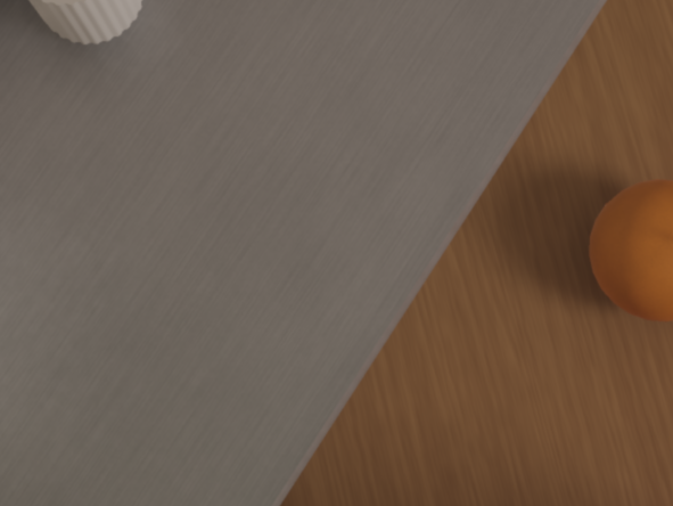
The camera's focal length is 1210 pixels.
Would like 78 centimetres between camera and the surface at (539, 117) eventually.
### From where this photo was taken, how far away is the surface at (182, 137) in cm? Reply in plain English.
26.1 centimetres.

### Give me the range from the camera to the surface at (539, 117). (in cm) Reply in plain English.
The surface at (539, 117) sits about 69.4 centimetres away.

